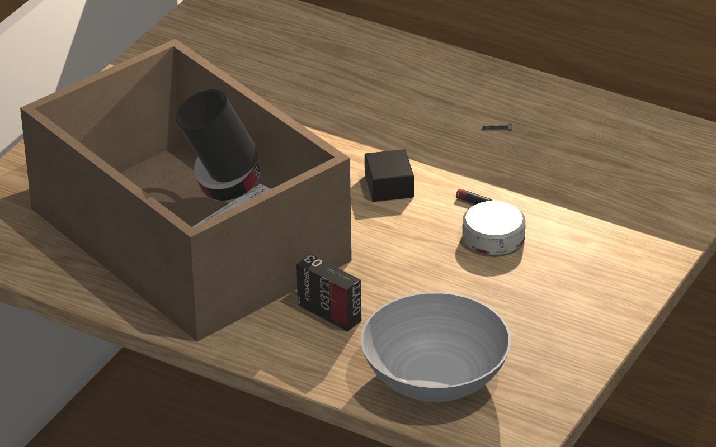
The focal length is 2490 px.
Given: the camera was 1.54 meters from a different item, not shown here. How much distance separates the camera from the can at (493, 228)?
about 3.34 meters
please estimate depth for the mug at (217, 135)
about 3.24 meters
